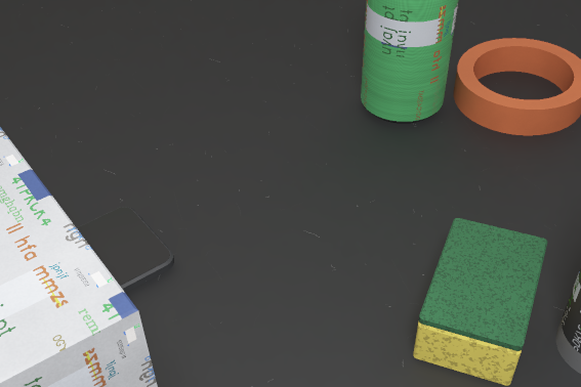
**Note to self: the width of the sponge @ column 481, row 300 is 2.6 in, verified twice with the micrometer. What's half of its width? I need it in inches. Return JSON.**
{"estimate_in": 1.3}

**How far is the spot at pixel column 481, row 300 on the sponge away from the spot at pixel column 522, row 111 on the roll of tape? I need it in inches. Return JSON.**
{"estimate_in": 9.9}

